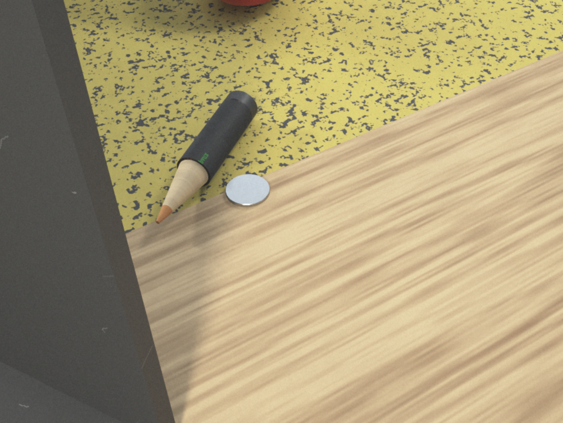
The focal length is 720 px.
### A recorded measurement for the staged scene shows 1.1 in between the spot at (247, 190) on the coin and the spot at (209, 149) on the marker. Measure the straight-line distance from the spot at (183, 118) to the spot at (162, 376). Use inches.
Straight line: 7.8 in.

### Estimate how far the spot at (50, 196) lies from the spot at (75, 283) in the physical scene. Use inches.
1.4 in

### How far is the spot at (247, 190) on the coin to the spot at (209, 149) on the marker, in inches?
I'll go with the given 1.1 in.

